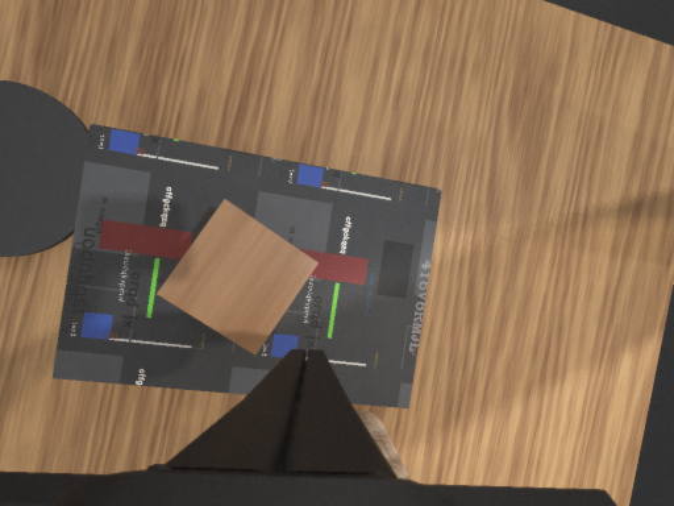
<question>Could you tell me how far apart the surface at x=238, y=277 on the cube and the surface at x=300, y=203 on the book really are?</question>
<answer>Approx. 61 millimetres.</answer>
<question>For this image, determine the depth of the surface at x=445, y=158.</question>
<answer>Approx. 221 millimetres.</answer>
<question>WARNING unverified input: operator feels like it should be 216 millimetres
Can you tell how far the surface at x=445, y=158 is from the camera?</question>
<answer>Approx. 221 millimetres.</answer>
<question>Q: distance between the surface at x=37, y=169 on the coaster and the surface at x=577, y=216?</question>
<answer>Approx. 345 millimetres.</answer>
